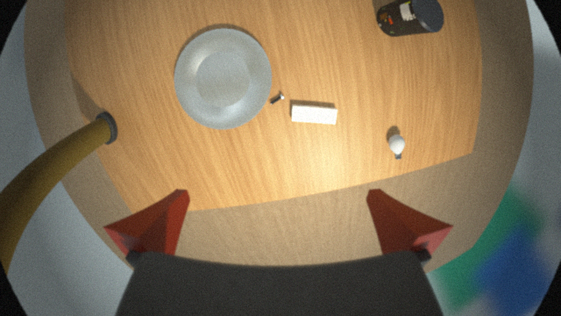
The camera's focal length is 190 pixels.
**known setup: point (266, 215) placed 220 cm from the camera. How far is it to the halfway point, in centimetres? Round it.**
It works out to 110 cm.

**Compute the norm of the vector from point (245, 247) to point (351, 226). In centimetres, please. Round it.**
It comes to 158 cm.

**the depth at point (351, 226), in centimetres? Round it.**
Depth: 232 cm.

